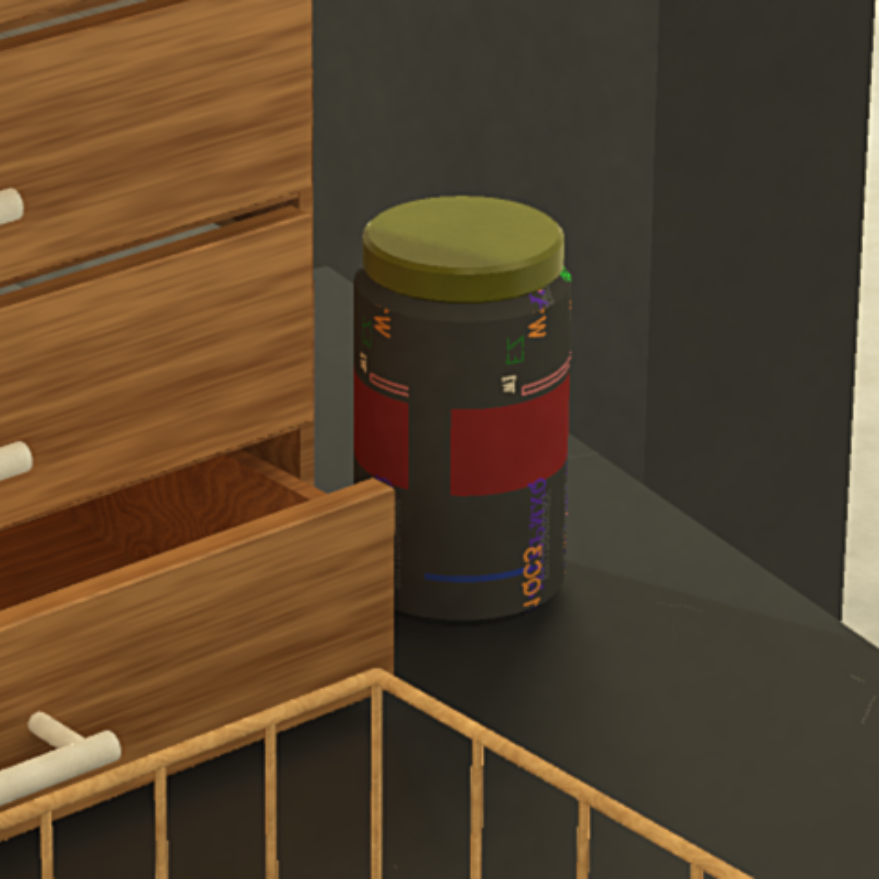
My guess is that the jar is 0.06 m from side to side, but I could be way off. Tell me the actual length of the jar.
0.17 m
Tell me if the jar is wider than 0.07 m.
yes
